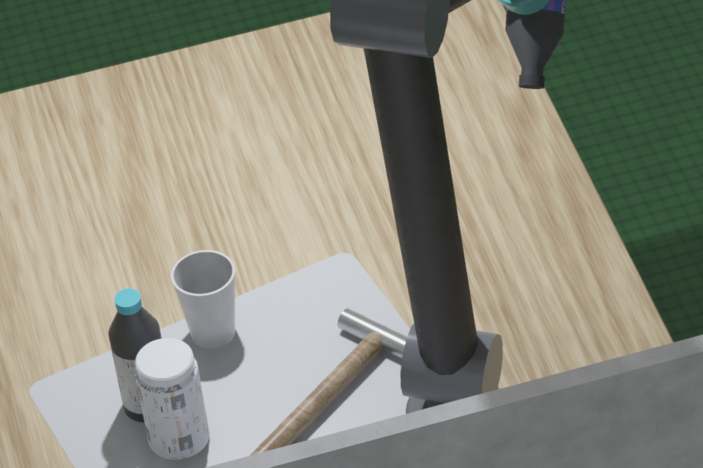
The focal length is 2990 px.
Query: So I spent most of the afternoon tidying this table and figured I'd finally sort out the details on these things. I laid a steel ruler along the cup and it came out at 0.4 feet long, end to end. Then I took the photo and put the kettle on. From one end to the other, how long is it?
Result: 0.4 feet
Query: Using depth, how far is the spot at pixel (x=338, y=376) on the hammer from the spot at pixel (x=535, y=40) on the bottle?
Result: ~1.6 feet
